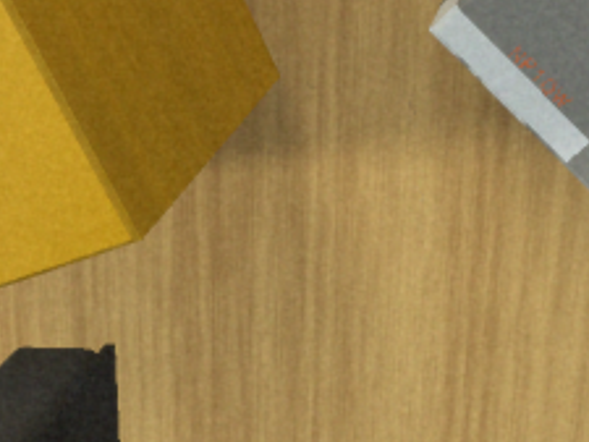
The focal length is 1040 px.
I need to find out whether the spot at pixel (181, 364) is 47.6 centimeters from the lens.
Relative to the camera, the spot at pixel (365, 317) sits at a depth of 18.9 centimeters.
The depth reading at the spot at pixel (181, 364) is 20.2 centimeters.
